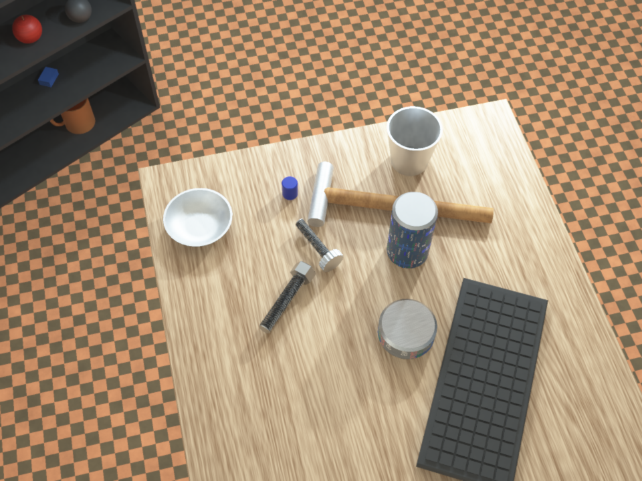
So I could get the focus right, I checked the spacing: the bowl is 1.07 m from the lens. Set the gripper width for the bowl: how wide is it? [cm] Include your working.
Depth = 107.0 cm, as given
Edge pixels: (163, 217), (231, 217)
Span in the image = 231 - 163 = 68 px
Focal length: about 850 px
Physical span = depth * span in the image / focal length = 107.0 * 68 / 850 = 8.6 cm
